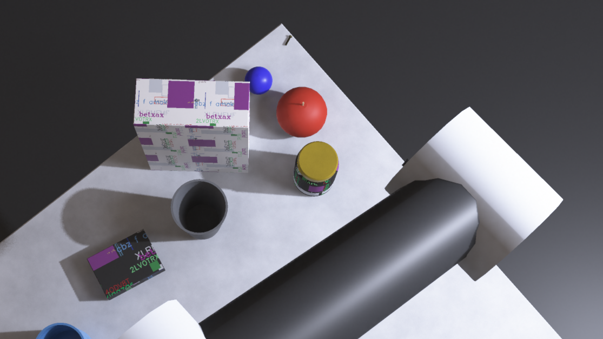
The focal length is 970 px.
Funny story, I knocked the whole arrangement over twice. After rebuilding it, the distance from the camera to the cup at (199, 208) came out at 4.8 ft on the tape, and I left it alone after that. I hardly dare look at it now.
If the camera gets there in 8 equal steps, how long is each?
0.6 ft
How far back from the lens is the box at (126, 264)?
4.7 ft
